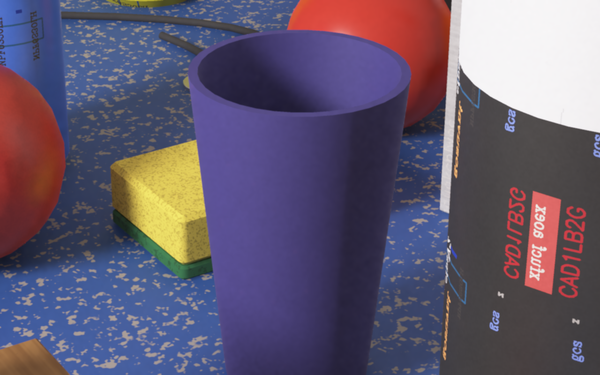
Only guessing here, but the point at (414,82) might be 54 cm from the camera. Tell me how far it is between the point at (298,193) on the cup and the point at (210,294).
About 12 cm, straight-line.

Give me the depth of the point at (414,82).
About 67.8 cm.

